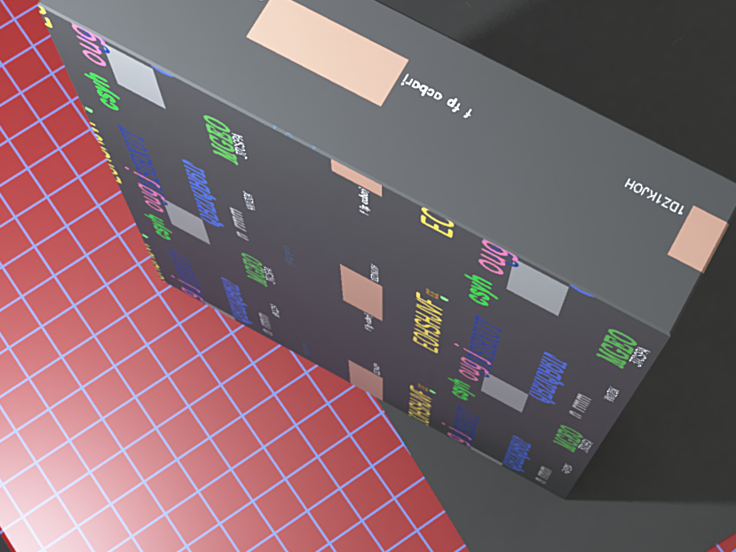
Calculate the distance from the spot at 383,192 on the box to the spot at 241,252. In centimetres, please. 17.1 centimetres
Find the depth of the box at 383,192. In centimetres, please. 49.4 centimetres
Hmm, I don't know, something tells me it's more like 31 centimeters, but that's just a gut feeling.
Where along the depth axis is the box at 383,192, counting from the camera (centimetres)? 49.4 centimetres
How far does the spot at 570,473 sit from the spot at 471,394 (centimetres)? 6.7 centimetres
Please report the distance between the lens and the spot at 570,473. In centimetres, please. 70.2 centimetres
